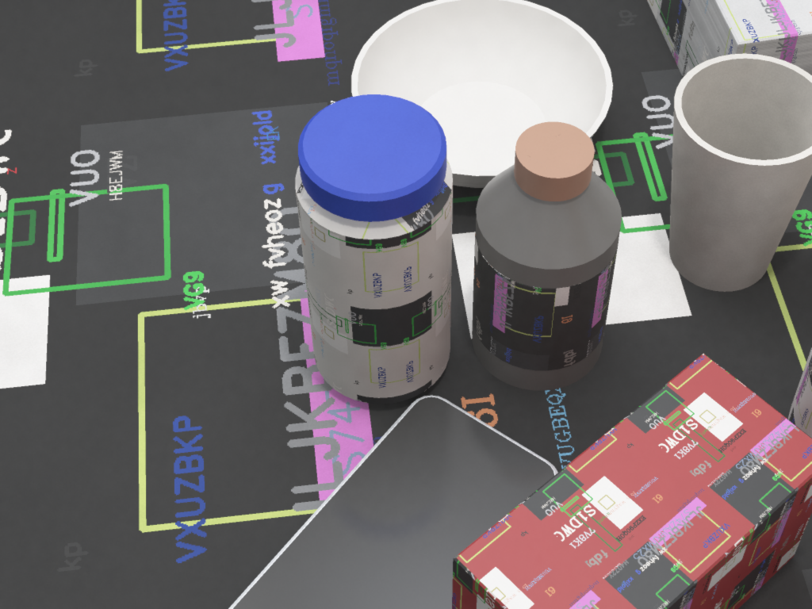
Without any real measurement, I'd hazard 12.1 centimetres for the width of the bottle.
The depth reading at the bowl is 73.6 centimetres.
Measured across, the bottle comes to 5.6 centimetres.
